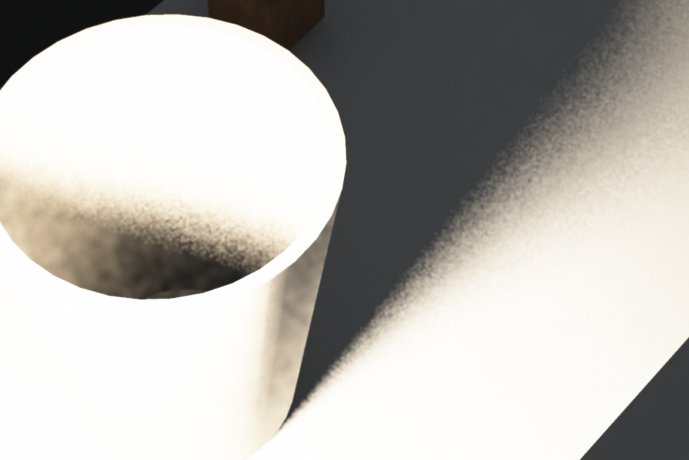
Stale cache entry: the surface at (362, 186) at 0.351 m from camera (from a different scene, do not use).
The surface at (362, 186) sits 0.486 m from the camera.
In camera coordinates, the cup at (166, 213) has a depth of 0.441 m.
